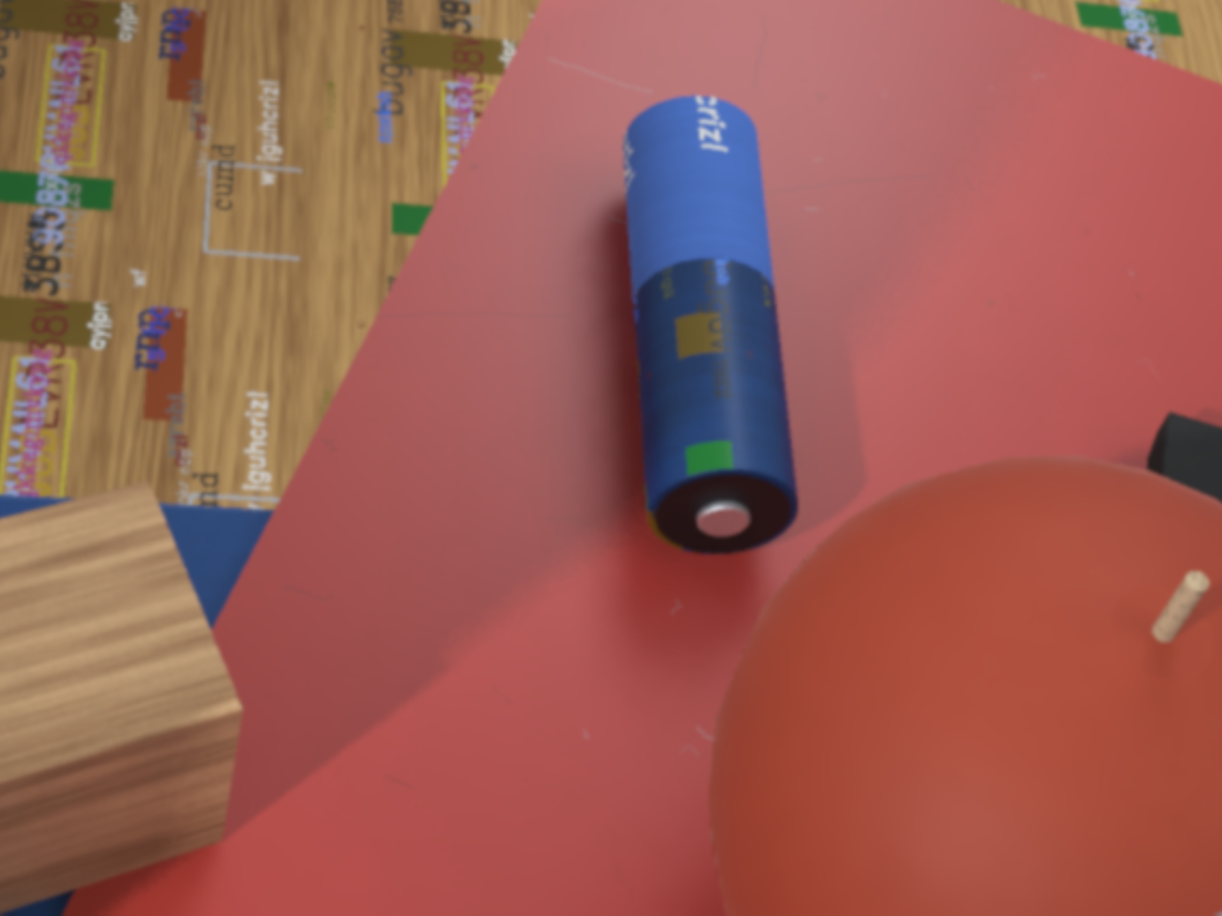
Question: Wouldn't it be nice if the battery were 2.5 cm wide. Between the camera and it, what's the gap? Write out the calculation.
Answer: Real span ≈ 2.0 cm
Opposite edges: (637, 329), (777, 320)
Span in pixels = sqrt((777 - 637)^2 + (329 - 320)^2) = 140 px
Focal length ≈ 2550 px
Distance = focal length * real span / span in pixels = 2550 * 2.0 / 140 = 36.4 cm
